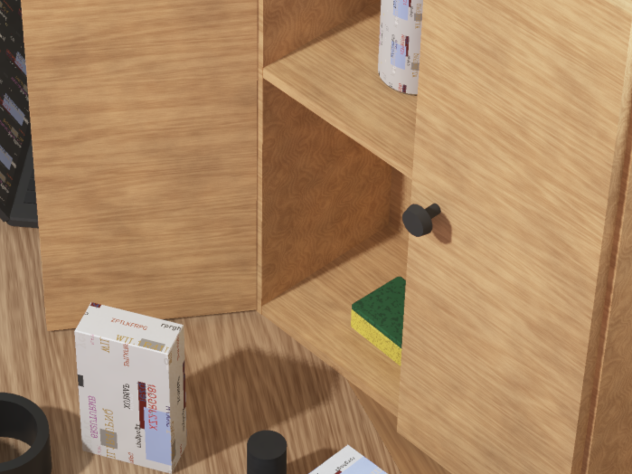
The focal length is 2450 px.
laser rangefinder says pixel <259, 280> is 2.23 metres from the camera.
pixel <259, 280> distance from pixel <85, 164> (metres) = 0.22
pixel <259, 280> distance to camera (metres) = 2.23
